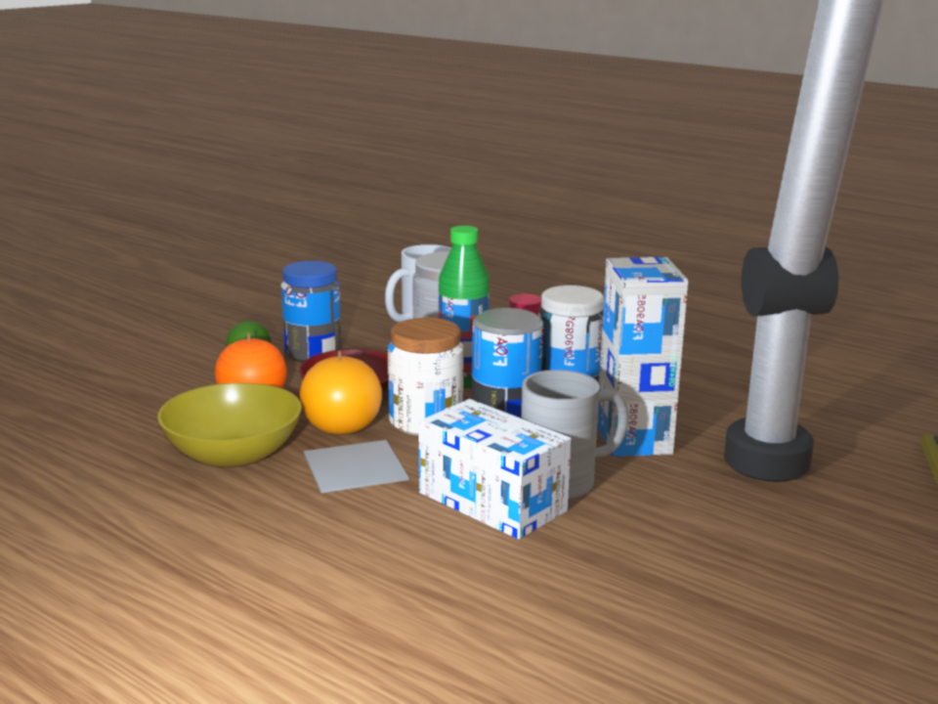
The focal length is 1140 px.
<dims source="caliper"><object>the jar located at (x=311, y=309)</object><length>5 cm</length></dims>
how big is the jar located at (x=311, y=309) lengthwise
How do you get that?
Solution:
Physical size = 5.0 cm (from the question)
No estimate is needed, so the answer is 5.0 cm.
